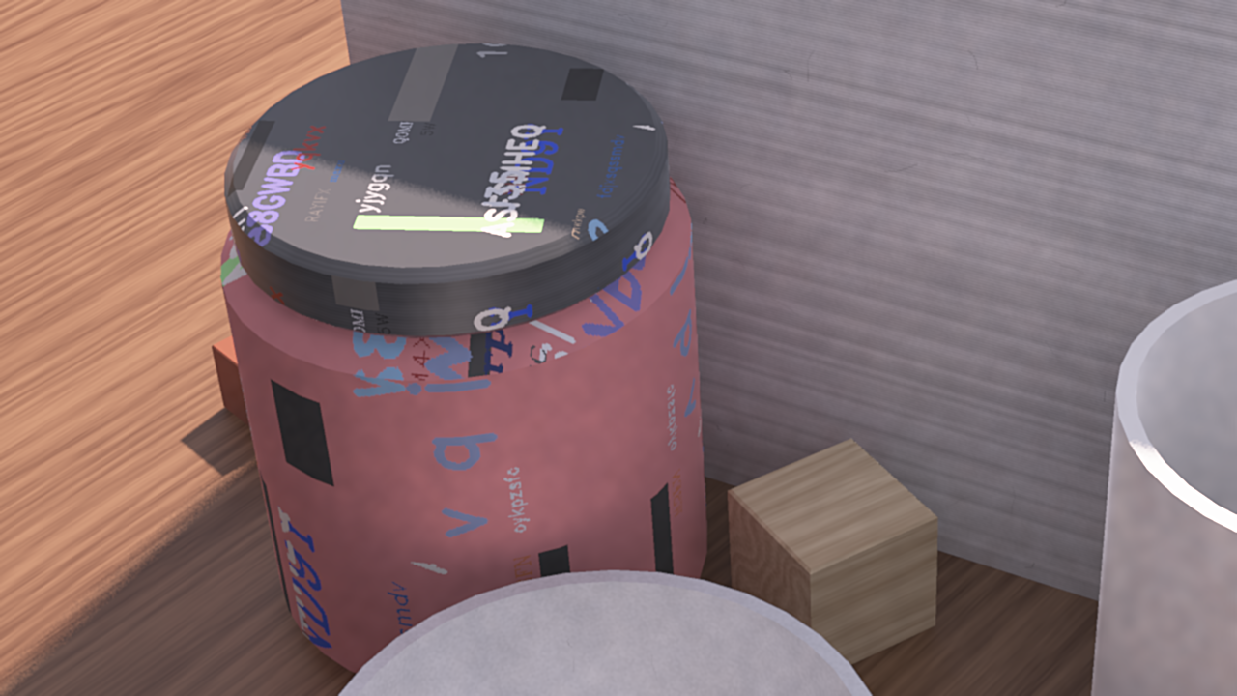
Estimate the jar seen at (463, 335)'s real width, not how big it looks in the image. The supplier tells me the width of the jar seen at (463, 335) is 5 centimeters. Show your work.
Real size = 5.0 cm, as given
No estimate is needed, so the answer is 5.0 cm.
